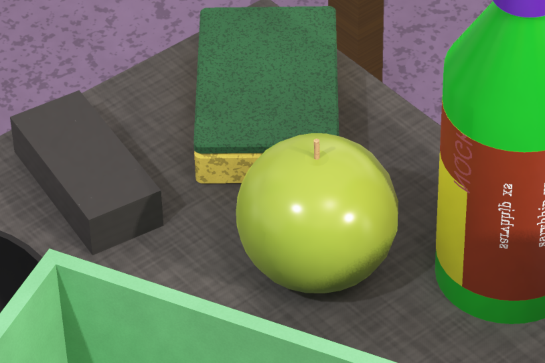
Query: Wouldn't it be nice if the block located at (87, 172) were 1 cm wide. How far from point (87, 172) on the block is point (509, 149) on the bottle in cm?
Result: about 21.8 cm
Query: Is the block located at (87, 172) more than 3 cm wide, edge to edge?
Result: yes
